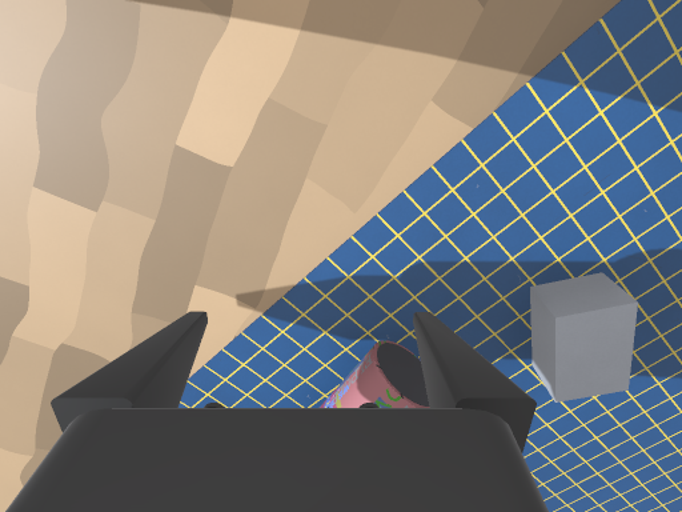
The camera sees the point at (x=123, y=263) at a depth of 6.1in.
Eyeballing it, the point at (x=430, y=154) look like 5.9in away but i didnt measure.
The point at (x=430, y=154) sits 5.4in from the camera.
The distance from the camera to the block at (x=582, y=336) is 5.7in.
